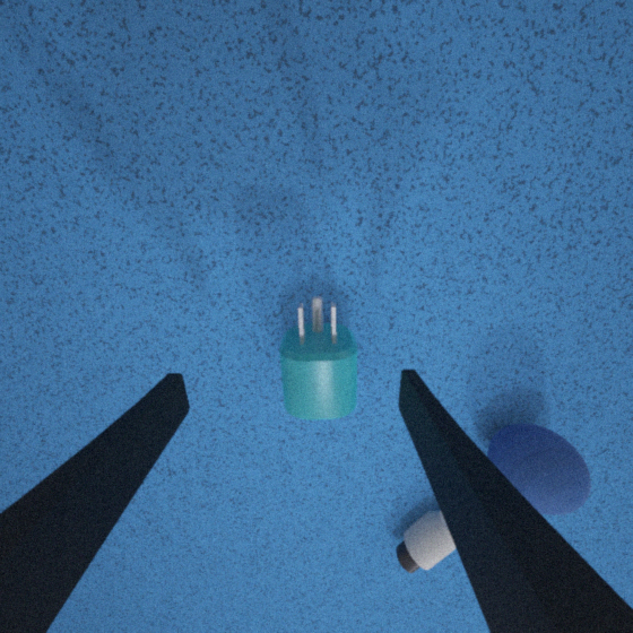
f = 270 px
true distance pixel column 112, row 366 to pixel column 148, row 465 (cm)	9.3
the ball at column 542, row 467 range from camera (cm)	11.9
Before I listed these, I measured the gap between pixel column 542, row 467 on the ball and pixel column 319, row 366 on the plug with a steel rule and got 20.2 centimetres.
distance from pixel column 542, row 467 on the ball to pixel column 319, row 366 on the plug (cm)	20.2
